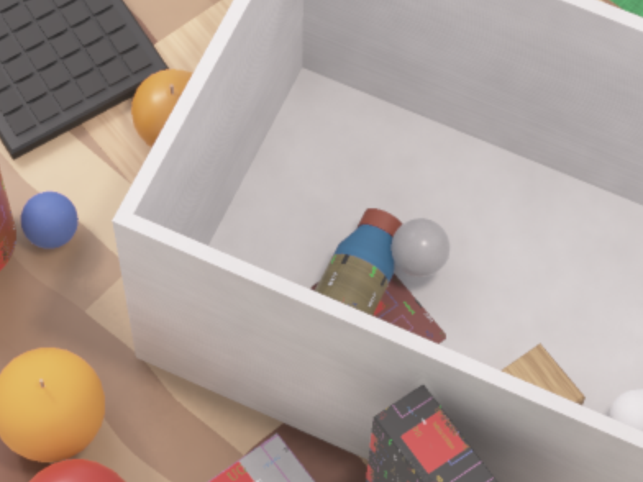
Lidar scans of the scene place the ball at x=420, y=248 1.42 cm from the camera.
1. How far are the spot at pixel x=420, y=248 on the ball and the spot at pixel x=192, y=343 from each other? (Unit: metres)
Roughly 0.17 m.
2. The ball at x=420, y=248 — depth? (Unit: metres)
Roughly 1.42 m. The 1.42 cm figure must have the wrong number or unit.
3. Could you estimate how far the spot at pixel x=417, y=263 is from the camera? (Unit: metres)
Roughly 1.43 m.
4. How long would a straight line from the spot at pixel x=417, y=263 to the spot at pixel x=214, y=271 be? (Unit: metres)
Roughly 0.22 m.
